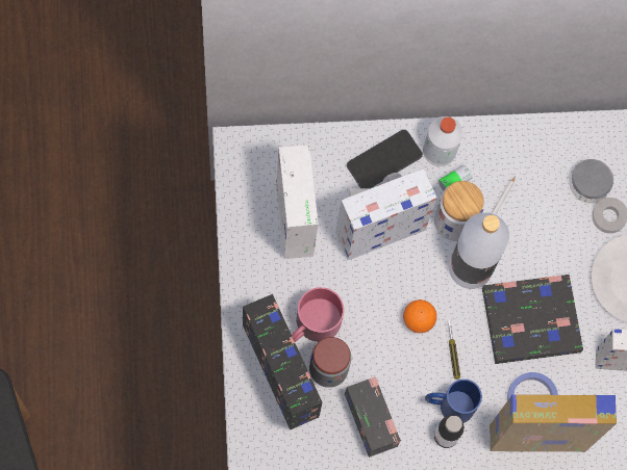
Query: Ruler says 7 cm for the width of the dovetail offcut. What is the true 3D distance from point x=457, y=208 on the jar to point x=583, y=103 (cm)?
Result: 83 cm
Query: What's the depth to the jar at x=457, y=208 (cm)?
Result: 348 cm
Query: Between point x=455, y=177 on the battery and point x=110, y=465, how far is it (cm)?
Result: 127 cm
